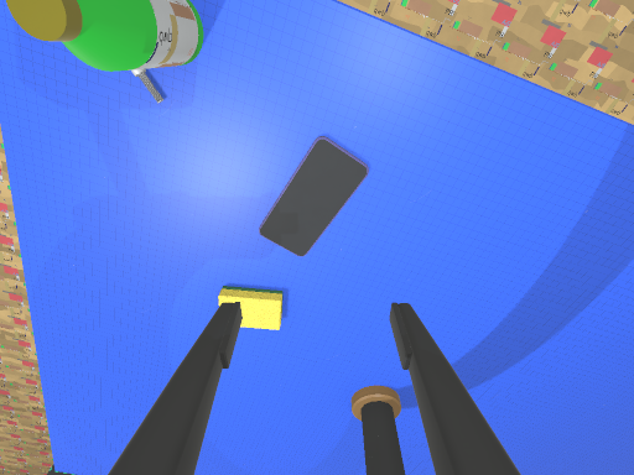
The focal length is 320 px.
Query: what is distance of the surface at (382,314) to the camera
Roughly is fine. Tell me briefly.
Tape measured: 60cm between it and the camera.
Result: 60cm.
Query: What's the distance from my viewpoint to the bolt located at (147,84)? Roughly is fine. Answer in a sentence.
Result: The depth is 40cm.
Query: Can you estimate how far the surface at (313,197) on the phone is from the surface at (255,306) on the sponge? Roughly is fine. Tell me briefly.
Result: 22cm
